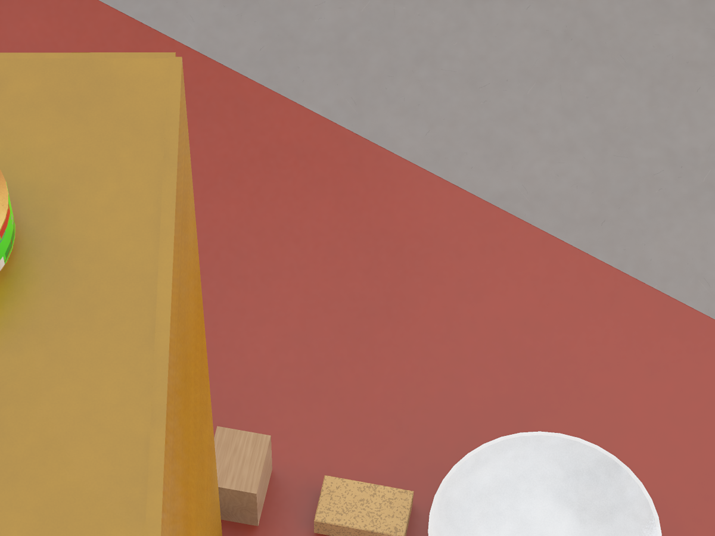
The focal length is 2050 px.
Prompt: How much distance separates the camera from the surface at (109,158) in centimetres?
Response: about 103.6cm

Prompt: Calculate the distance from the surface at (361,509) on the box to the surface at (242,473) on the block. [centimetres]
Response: about 9.5cm

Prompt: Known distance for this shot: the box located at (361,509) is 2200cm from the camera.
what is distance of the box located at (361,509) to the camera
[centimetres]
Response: About 153.1cm, going by the photo. Is 2200cm a typo?

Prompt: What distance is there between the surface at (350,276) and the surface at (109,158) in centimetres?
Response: about 65.4cm

